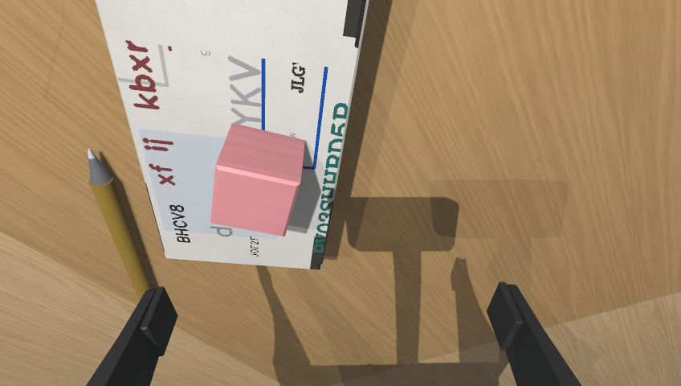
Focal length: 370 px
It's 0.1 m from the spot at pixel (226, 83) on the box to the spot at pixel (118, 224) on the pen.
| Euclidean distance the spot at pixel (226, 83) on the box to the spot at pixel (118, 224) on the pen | 0.1 m |
